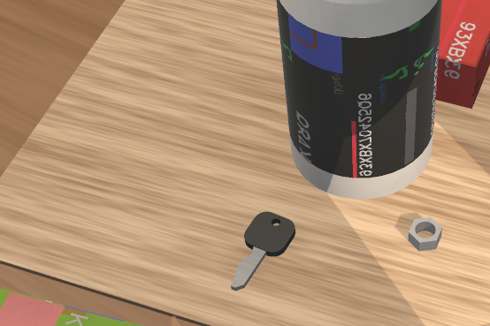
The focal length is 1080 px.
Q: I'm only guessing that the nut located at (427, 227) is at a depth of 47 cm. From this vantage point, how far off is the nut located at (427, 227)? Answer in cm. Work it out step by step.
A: True size ≈ 1.4 cm
Edges: (410, 227), (439, 240)
Apparent size = √((439 − 410)² + (240 − 227)²) = 32 px
Distance = focal length × true size / apparent size = 1080 × 1.4 / 32 = 47.2 cm
